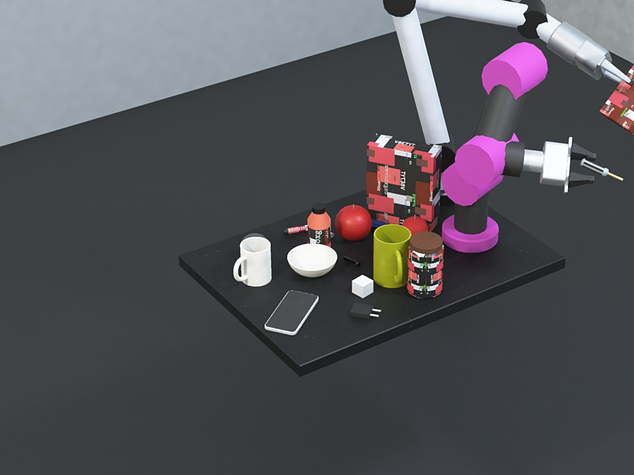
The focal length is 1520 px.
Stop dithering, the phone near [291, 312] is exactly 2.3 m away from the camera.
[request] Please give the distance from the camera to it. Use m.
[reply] 2.3 m
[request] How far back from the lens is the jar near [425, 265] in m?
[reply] 2.3 m
